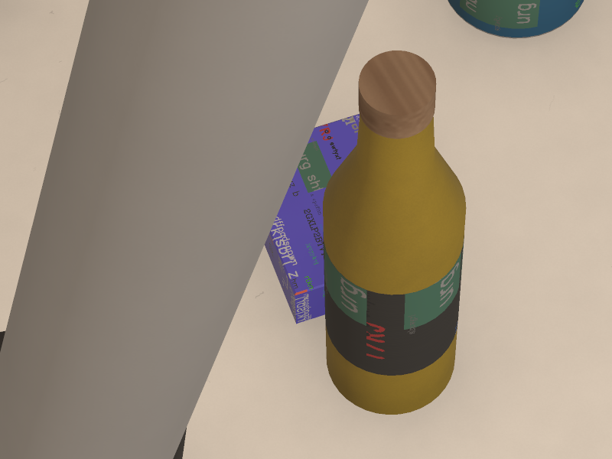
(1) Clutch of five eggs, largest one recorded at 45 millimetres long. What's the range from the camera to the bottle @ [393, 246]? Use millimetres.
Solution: 1026 millimetres
